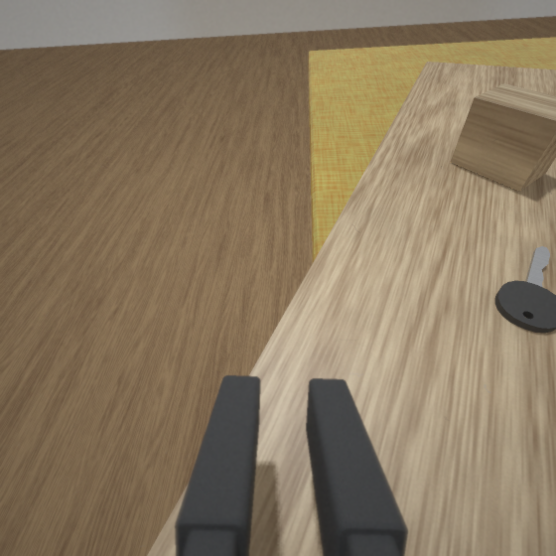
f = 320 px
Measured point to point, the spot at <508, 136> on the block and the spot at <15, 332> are 53.9 inches apart.
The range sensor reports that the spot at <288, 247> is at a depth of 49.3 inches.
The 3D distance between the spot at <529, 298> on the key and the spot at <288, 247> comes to 44.2 inches.
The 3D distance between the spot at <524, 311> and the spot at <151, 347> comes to 39.8 inches.
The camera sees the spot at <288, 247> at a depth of 49.3 inches.
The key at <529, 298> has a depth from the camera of 5.5 inches.
